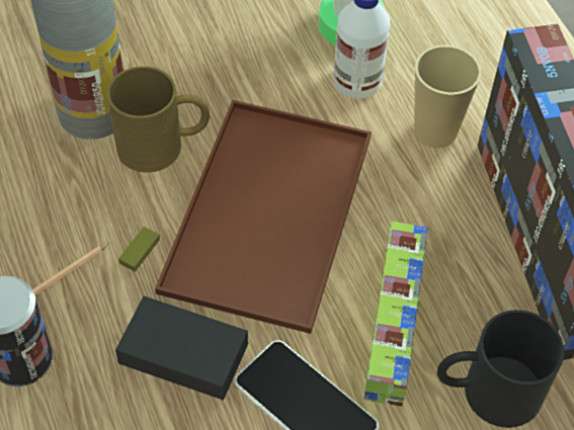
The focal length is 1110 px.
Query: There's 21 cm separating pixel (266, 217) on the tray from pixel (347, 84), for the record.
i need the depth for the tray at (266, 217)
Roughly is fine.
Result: 127 cm
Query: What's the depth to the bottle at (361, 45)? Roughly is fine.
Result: 130 cm
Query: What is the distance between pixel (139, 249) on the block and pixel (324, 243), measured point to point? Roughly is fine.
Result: 21 cm
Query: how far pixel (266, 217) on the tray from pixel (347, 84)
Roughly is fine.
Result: 21 cm
